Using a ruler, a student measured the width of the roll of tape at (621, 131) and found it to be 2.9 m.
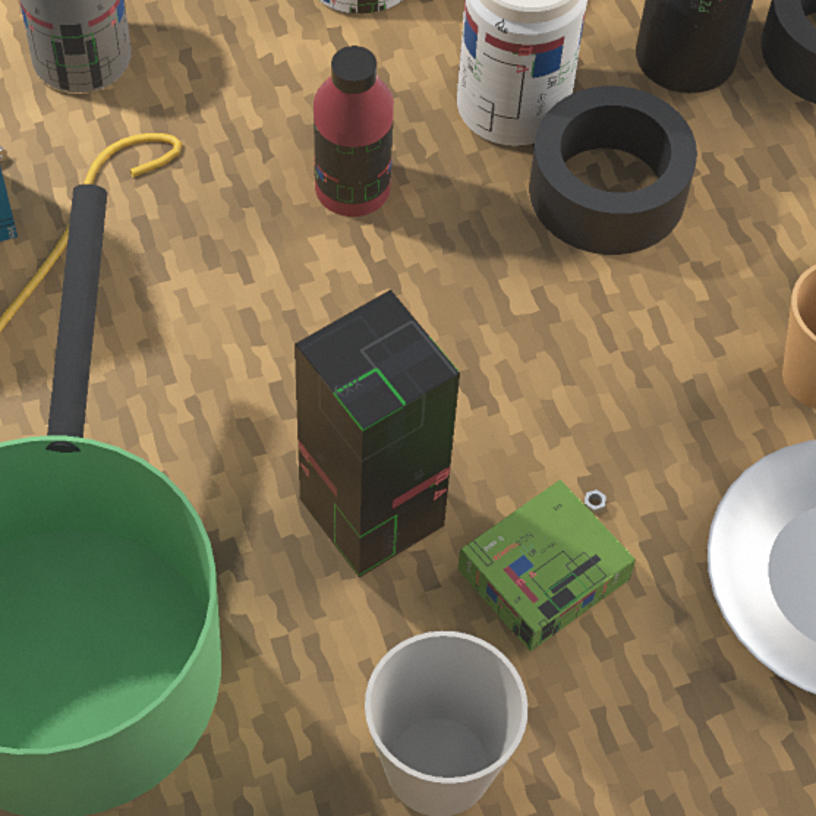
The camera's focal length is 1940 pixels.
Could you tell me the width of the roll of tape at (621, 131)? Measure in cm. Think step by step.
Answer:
2.9 m can't be right, so I'll go by the picture.
Depth ~ 132.0 cm
Edges: (534, 157), (690, 183)
Apparent size = sqrt((690 - 534)**2 + (183 - 157)**2) = 158 px
Real size = depth * apparent size / focal length = 132.0 * 158 / 1940 = 10.8 cm
